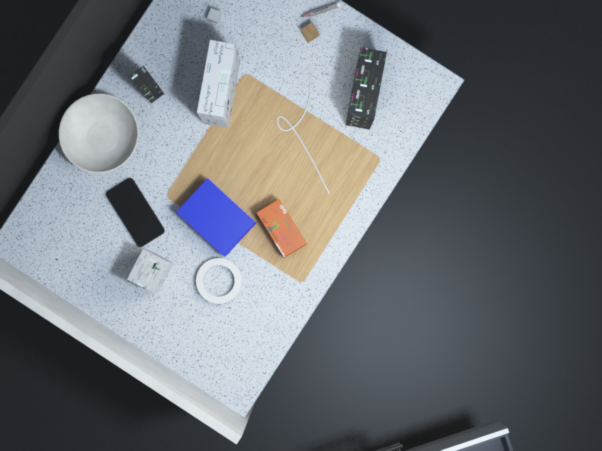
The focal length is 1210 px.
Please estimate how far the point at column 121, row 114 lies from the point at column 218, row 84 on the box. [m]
0.31 m
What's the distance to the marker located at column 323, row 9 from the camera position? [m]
2.95 m
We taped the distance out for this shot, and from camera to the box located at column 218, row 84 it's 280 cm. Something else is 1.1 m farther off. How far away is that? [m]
3.9 m
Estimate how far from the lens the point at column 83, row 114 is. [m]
2.99 m
